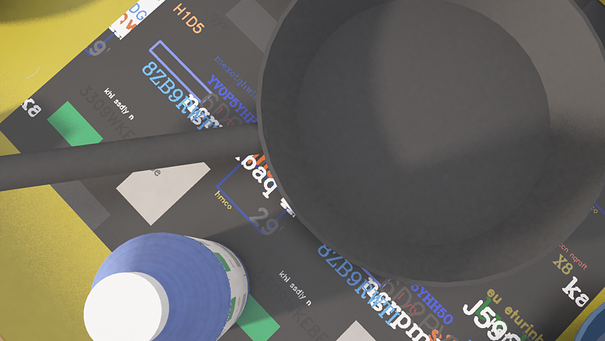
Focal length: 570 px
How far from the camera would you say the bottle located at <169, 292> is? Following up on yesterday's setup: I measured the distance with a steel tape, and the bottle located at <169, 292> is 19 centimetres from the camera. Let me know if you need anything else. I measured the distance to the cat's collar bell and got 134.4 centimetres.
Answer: 19 centimetres
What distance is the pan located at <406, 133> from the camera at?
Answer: 32.5 centimetres
